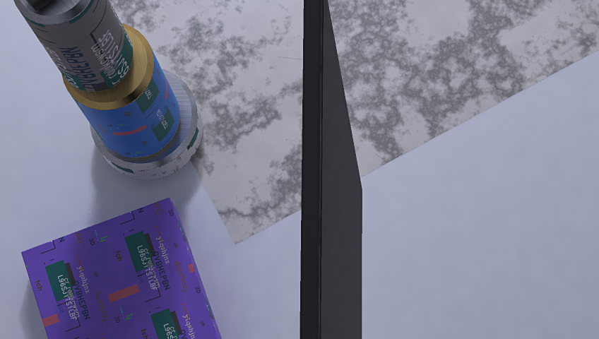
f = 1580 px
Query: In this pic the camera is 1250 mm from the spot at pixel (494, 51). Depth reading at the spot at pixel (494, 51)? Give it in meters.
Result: 1.25 m.
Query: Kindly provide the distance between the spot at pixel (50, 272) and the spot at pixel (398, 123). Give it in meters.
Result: 0.293 m.
